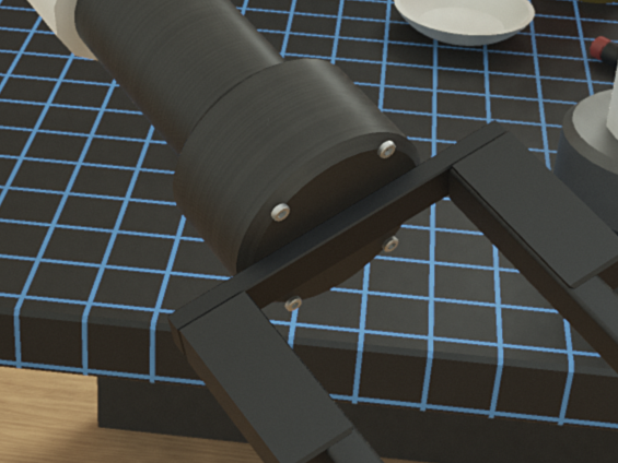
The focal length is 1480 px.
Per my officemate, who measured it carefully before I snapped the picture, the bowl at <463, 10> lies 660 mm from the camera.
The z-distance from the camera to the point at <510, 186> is 314 mm.
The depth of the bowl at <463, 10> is 660 mm.
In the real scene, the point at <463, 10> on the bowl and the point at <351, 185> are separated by 366 mm, point to point.
